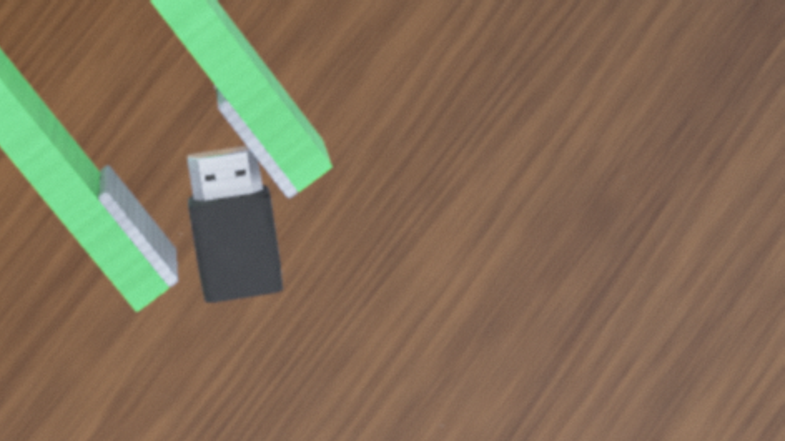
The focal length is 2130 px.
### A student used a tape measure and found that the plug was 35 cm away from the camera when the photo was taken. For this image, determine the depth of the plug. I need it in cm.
35 cm.

